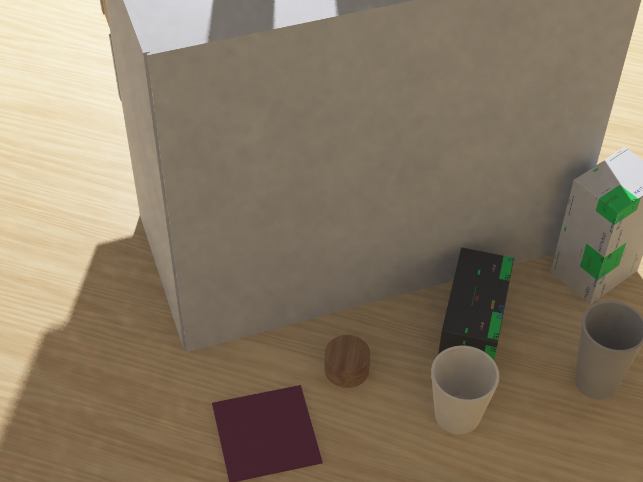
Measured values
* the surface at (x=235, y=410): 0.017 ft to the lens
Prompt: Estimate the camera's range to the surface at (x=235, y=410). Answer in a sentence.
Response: 0.017 ft can't be right. It looks like about 4.1 ft.

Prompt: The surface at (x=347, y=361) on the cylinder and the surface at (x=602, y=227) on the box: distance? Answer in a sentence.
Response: They're about 1.1 ft apart.

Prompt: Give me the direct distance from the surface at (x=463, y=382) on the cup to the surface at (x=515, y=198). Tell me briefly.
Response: Around 0.7 ft, point to point.

